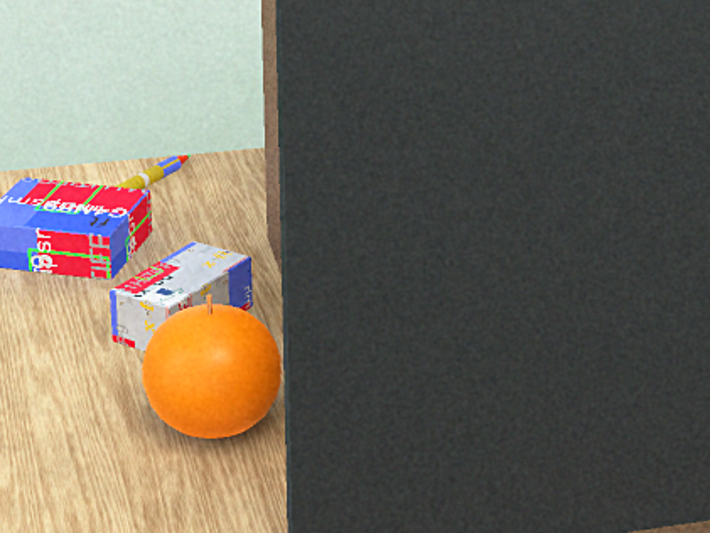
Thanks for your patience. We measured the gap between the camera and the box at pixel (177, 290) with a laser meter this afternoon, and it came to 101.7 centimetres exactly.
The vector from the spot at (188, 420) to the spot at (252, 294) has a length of 15.1 centimetres.
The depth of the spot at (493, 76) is 56.9 centimetres.
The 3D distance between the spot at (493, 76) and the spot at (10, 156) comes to 97.5 centimetres.
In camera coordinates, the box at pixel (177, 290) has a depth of 101.7 centimetres.
